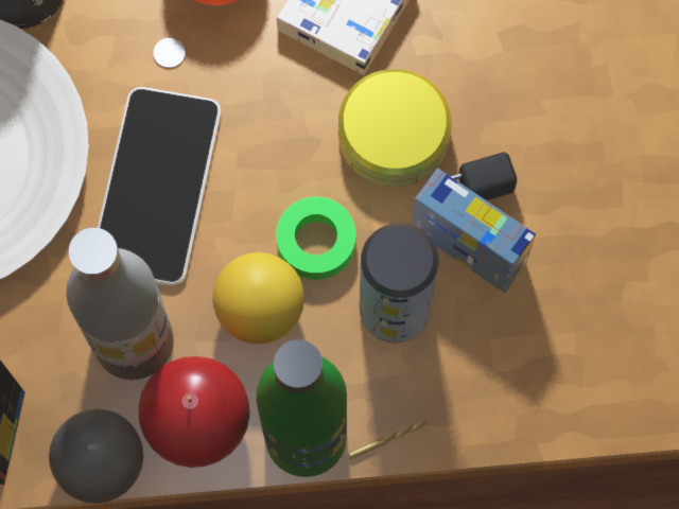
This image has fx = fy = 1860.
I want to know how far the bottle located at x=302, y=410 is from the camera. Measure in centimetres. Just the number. 119
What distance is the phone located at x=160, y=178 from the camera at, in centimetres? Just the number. 141
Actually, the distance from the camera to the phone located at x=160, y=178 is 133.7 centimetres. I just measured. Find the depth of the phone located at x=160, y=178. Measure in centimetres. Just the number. 133.7
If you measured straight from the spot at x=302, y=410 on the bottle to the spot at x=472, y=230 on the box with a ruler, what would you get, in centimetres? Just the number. 20.4
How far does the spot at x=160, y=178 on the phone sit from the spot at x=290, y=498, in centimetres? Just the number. 62.5
